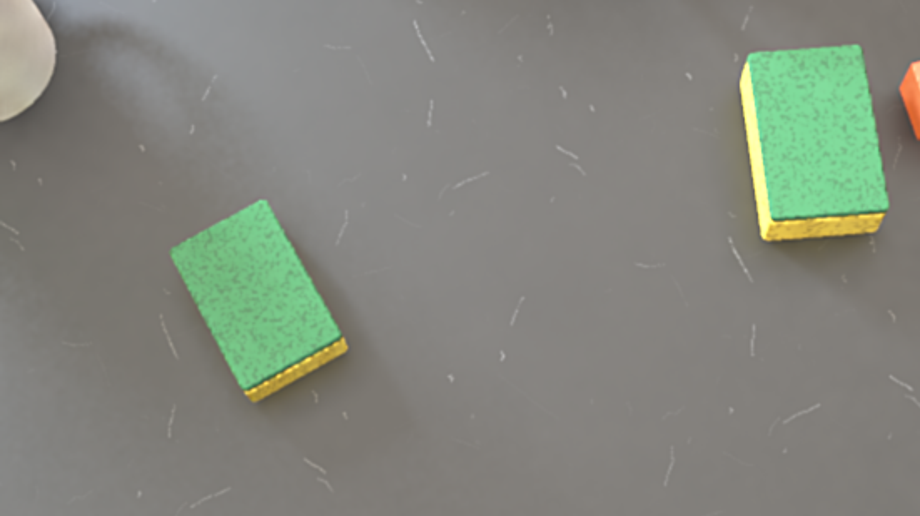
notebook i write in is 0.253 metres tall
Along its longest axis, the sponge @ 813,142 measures 0.098 metres.
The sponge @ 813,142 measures 0.064 metres across.
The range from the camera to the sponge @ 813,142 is 0.832 metres.
